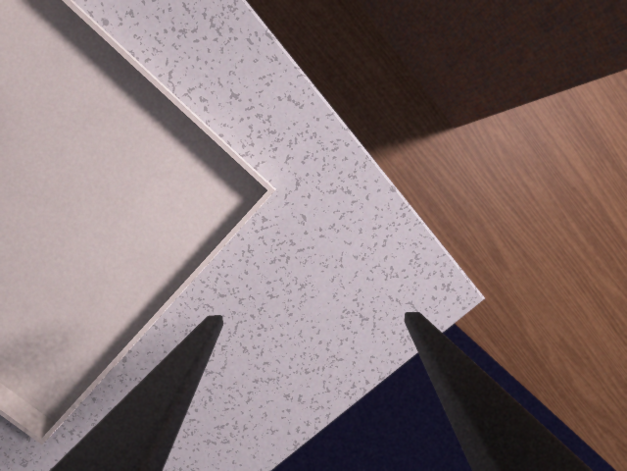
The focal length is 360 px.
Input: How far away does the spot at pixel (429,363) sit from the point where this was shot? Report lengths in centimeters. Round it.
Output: 11cm
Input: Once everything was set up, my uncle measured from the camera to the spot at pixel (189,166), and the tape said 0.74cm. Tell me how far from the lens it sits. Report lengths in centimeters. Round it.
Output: Roughly 22cm. The 0.74cm figure must have the wrong number or unit.
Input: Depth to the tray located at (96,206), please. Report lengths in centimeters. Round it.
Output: 22cm
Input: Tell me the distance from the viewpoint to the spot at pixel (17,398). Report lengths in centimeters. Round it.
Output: 23cm
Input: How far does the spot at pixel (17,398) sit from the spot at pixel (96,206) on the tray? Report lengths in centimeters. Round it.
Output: 14cm
